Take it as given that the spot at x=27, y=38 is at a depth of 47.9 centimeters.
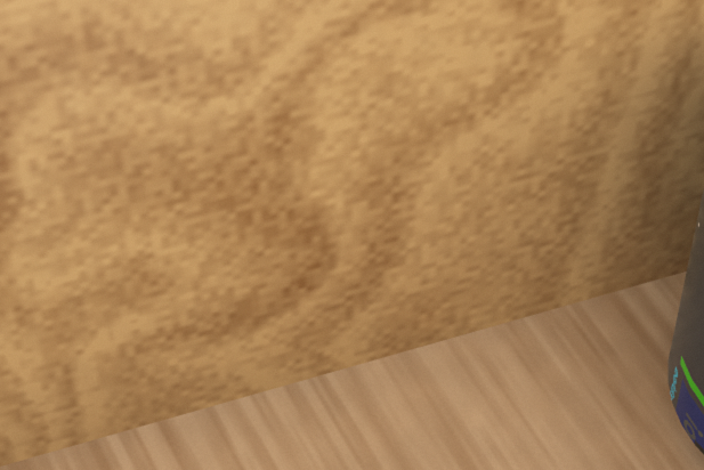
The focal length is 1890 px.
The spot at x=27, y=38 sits 47.9 centimeters from the camera.
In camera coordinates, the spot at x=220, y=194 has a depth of 54.8 centimeters.
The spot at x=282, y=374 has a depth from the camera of 62.4 centimeters.
